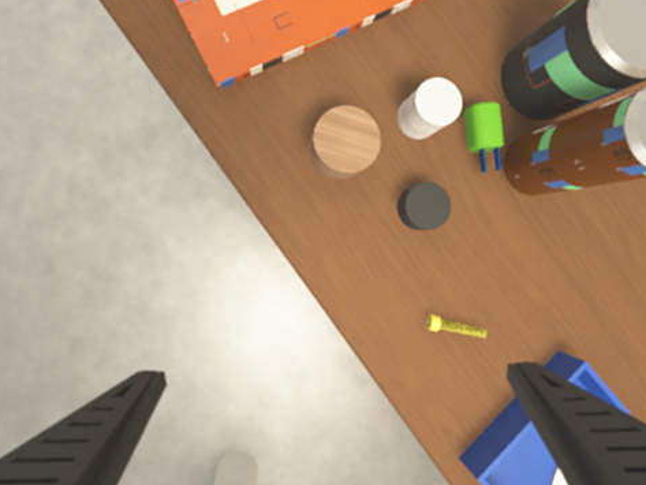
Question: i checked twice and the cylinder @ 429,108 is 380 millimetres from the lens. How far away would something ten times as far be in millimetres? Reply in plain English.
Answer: Going by the figure you gave, it's 3800 millimetres.

